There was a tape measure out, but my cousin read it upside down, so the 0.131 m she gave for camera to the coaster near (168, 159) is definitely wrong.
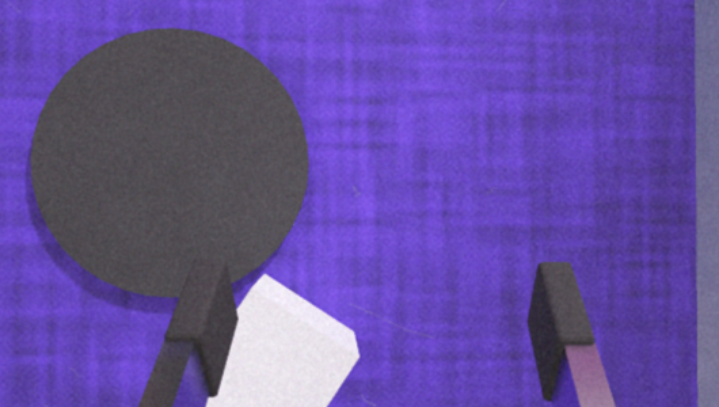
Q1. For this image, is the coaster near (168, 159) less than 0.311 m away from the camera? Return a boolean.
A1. True

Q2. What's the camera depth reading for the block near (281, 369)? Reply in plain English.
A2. Relative to the camera, the block near (281, 369) sits at a depth of 0.185 m.

